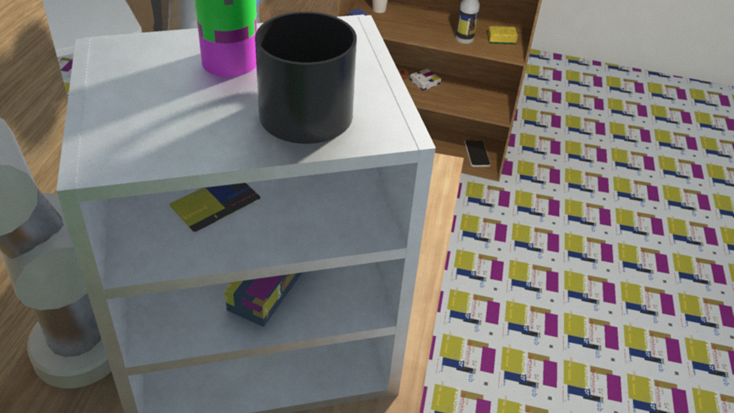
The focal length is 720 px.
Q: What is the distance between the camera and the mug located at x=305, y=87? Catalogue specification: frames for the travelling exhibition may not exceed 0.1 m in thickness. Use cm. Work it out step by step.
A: Physical size: about 8.7 cm
Edges: (256, 77), (354, 77)
Size in the image = 354 - 256 = 98 px
Distance = focal length * physical size / size in the image = 720 * 8.7 / 98 = 63.9 cm
